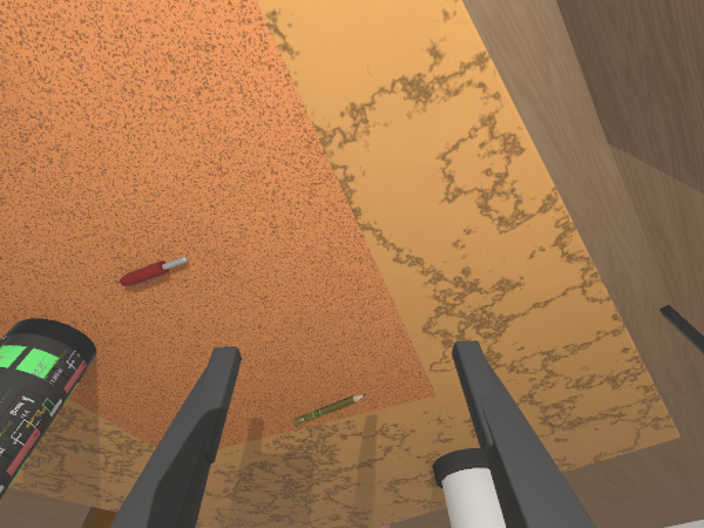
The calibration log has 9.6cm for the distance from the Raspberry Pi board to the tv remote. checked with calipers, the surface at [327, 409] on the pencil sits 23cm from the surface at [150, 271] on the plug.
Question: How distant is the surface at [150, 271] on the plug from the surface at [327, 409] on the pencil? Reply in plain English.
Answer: Straight line: 23cm.

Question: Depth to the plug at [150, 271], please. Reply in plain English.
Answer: 23.8cm.

